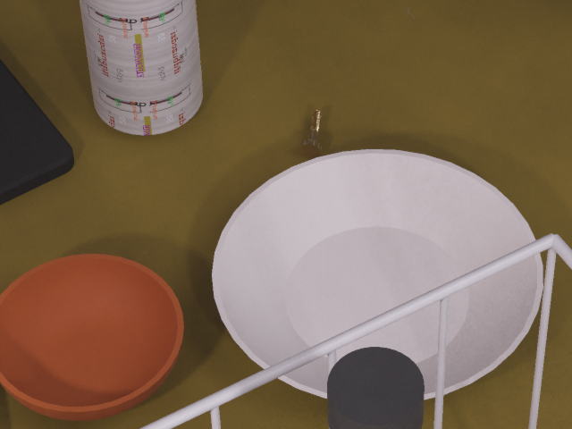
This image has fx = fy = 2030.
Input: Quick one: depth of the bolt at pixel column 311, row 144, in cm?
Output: 109 centimetres
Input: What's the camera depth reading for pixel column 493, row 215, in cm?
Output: 104 centimetres
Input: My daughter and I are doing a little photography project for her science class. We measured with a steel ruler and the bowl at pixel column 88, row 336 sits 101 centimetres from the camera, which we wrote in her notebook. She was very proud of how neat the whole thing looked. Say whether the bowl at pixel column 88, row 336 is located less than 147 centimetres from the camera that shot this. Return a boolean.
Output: True
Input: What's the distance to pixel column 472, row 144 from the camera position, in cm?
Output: 109 centimetres
